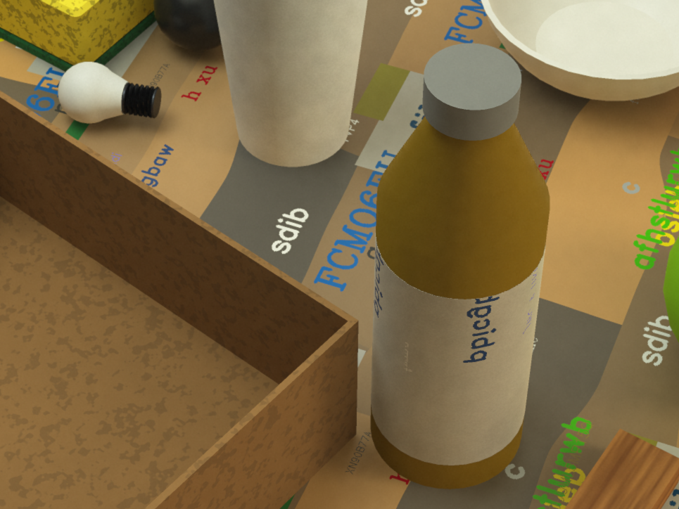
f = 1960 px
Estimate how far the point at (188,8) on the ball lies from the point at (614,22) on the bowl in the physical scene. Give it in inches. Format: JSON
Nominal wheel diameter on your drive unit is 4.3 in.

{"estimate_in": 7.6}

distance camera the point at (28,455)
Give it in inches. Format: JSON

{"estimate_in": 28.4}

